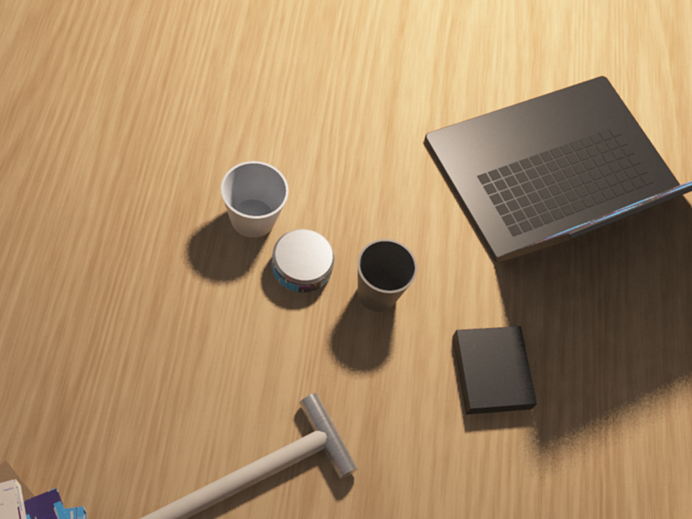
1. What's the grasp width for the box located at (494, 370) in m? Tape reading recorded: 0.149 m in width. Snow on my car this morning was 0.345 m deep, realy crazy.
0.149 m
